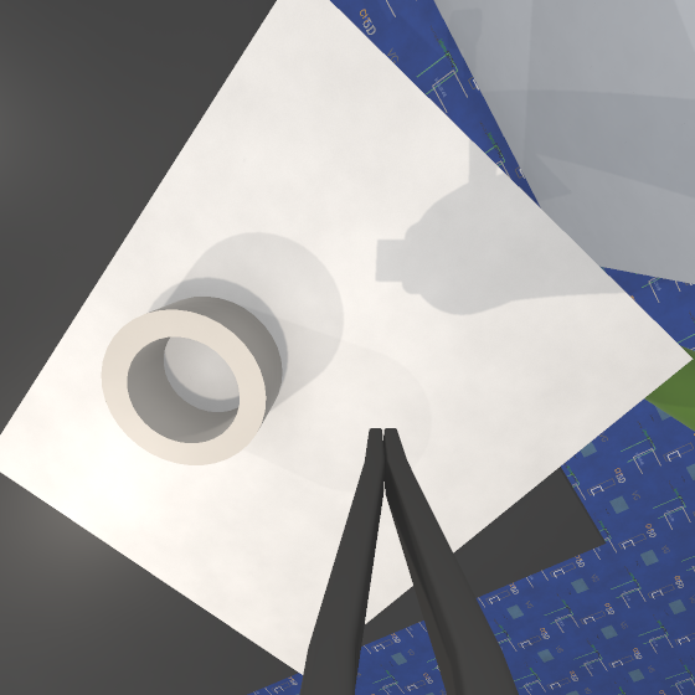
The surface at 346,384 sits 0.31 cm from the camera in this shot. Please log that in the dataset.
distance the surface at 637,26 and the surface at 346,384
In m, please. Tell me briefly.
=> That's roughly 0.511 m.
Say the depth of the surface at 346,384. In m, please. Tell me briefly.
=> Roughly 0.308 m. The 0.31 cm figure must have the wrong number or unit.
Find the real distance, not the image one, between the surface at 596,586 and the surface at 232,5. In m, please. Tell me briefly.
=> It comes to 1.651 m.
